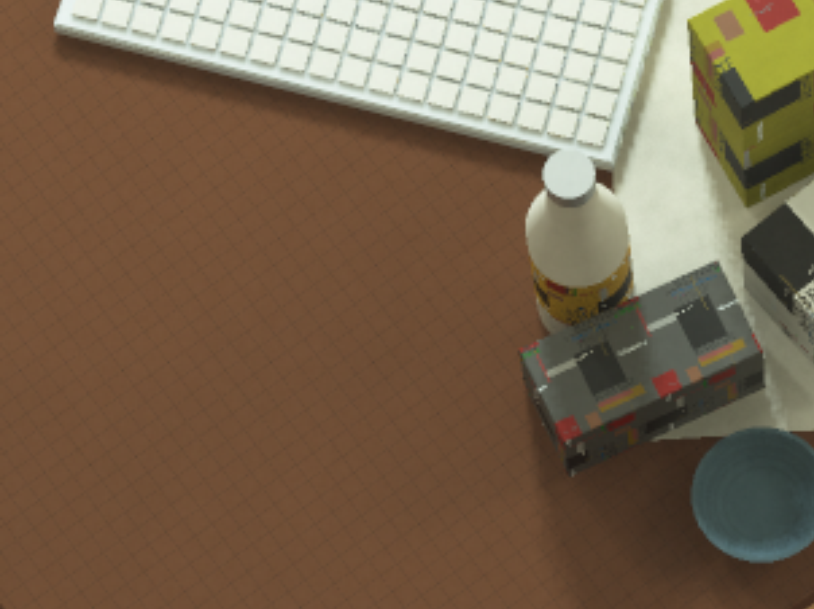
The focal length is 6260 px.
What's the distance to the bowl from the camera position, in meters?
3.77 meters.

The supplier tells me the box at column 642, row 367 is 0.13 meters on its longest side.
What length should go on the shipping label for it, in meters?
0.13 meters.

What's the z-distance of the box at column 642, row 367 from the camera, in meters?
3.63 meters.

